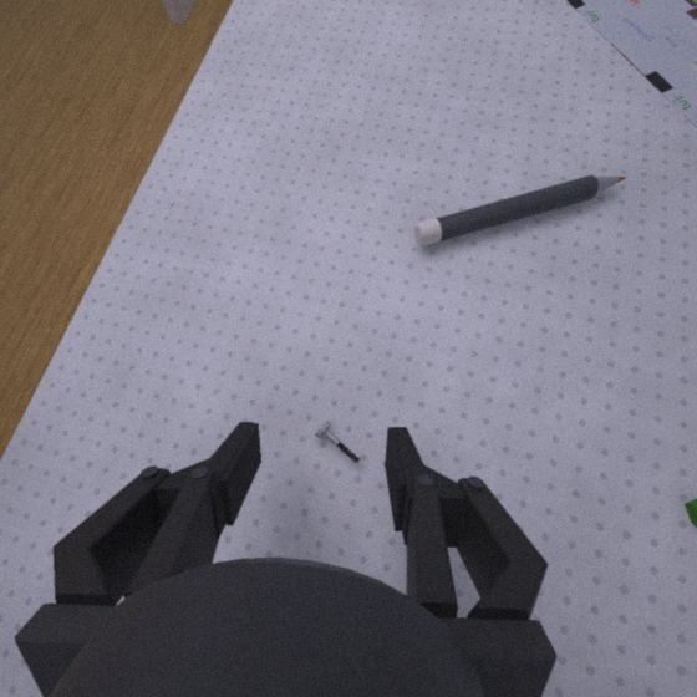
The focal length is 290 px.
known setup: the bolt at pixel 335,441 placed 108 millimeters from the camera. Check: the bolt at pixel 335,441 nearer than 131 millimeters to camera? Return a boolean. True
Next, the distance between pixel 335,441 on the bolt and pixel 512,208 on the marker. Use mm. 120 millimeters
